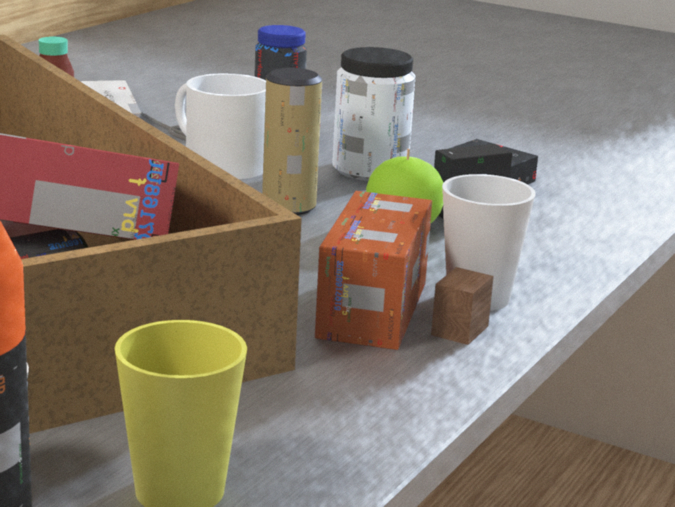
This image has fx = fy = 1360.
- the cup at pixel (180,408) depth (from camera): 78.3 cm
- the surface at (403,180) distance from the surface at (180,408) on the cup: 51.2 cm
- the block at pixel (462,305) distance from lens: 105.4 cm
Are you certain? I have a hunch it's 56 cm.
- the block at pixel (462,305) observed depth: 105.4 cm
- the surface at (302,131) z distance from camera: 127.6 cm
